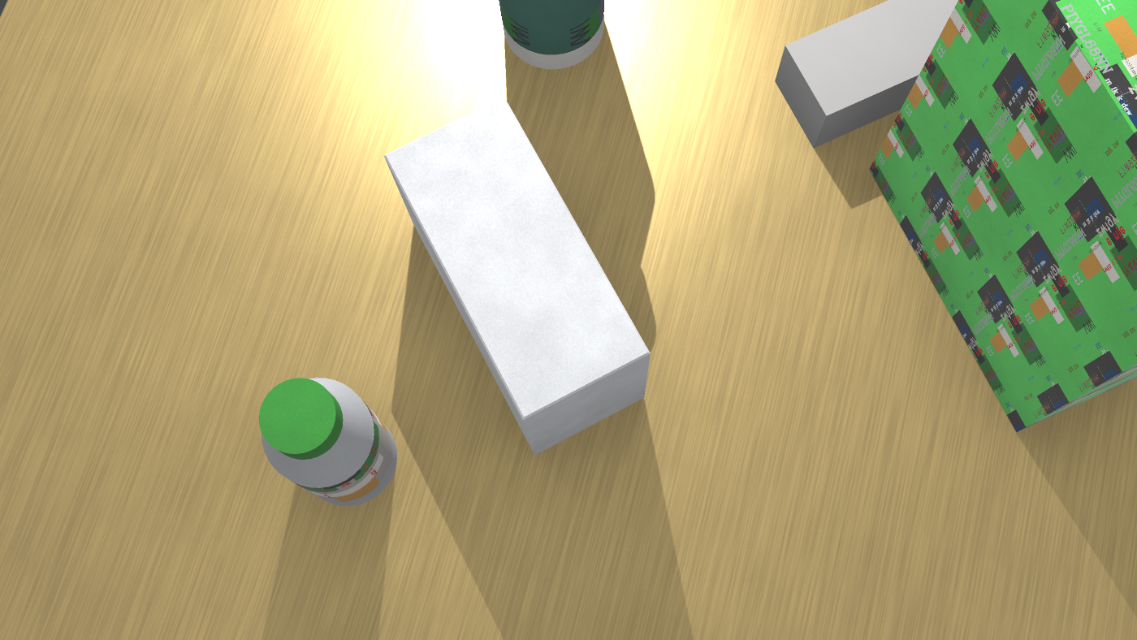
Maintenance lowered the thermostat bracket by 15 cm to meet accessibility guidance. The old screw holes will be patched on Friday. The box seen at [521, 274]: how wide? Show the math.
Distance ≈ 48.6 cm
Edges: (456, 306), (585, 239)
Apparent size = √((585 − 456)² + (306 − 239)²) = 145 px
Focal length ≈ 1180 px
True size = distance × apparent size / focal length = 48.6 × 145 / 1180 = 6.0 cm
